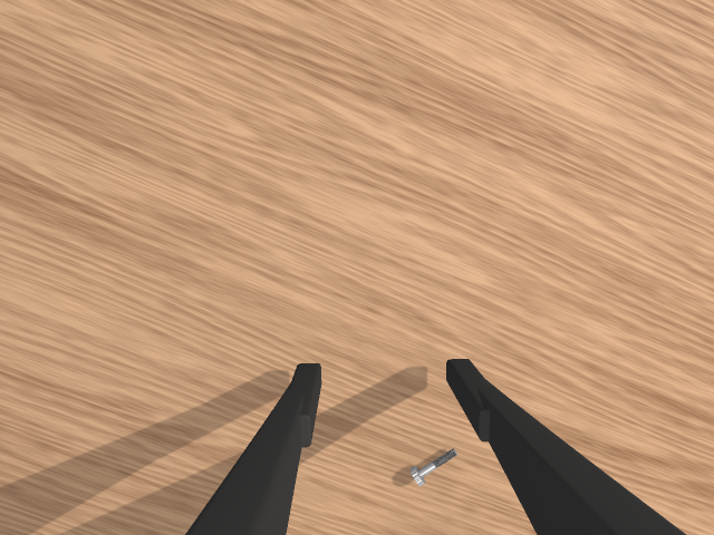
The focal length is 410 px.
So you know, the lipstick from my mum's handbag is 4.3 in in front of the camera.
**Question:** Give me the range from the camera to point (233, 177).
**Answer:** Maybe 5.7 in.

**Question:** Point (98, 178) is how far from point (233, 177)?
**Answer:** Just about 1.8 in.

